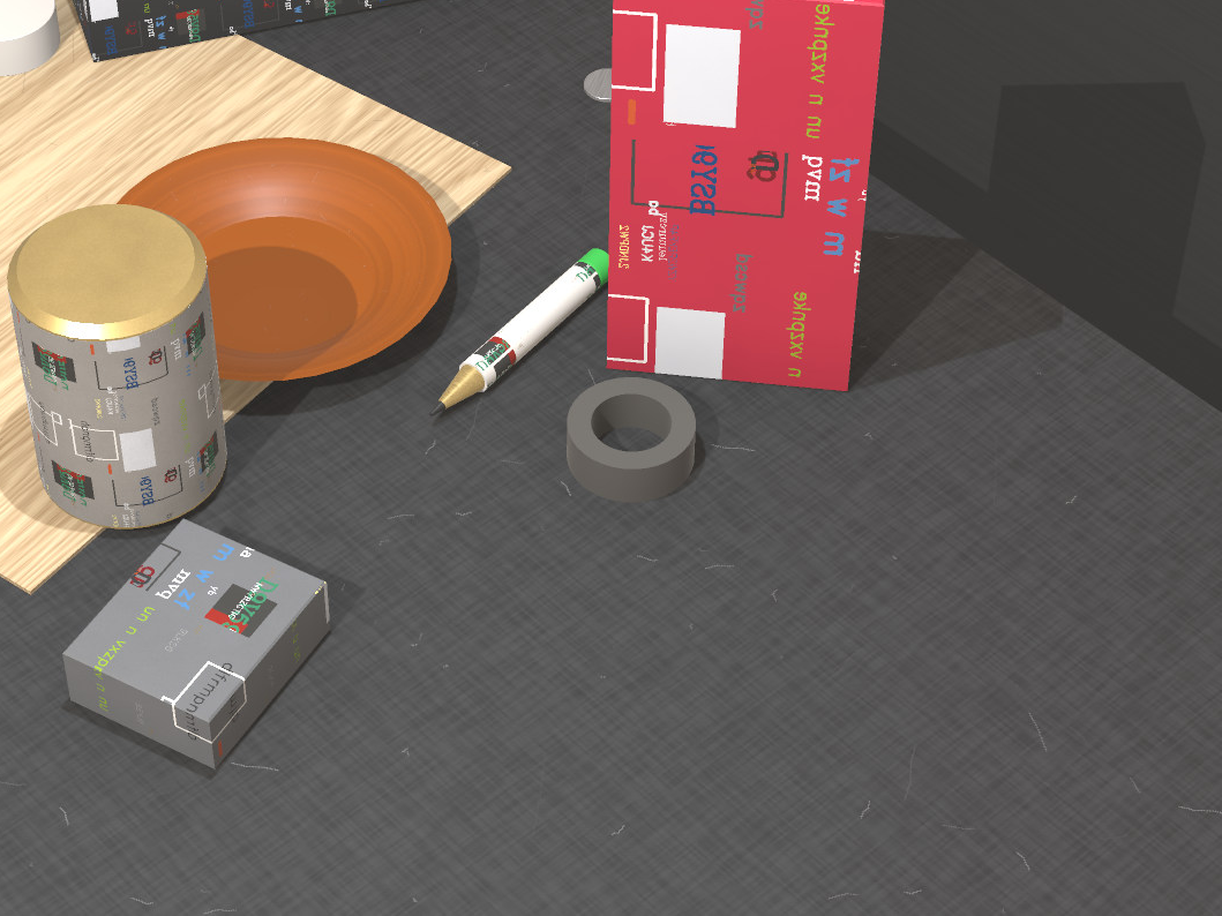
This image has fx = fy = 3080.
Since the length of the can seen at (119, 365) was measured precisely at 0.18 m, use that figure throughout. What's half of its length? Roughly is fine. Going by the figure you gave, it's 0.09 m.
